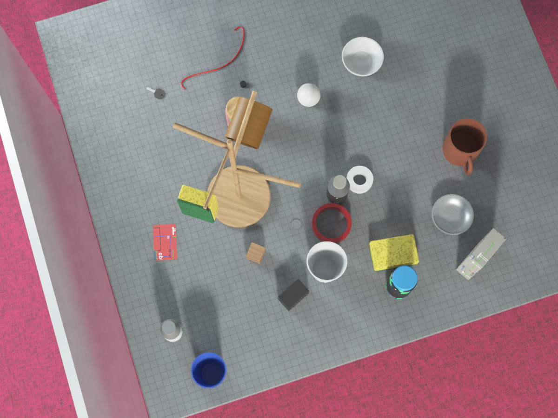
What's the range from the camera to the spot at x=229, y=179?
7.5 ft
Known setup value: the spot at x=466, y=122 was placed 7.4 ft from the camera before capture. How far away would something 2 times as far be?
14.8 ft
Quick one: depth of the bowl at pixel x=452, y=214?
7.5 ft
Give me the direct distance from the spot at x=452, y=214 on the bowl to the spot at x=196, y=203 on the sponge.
2.3 ft
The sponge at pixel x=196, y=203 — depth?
6.2 ft
